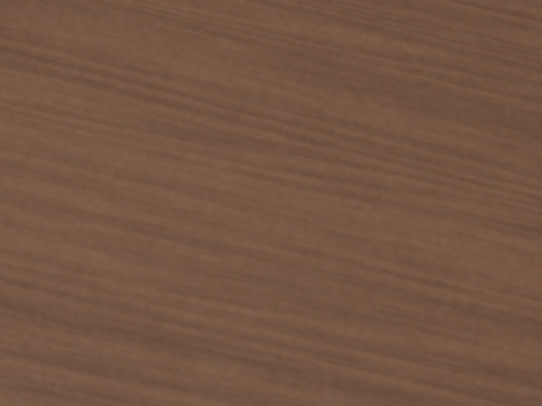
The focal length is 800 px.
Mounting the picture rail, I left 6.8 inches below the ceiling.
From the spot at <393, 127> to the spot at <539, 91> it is 2.3 inches.
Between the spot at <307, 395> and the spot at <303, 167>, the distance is 2.7 inches.
